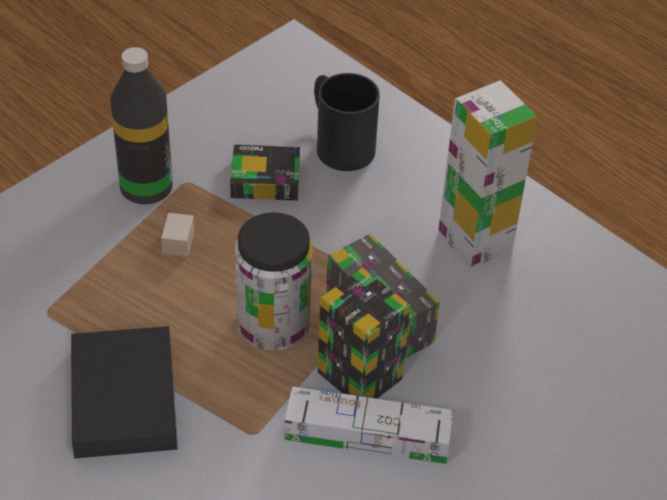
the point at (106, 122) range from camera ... 9.8 feet
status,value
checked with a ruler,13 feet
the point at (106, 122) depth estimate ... 13 feet
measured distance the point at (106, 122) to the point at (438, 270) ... 6.1 feet
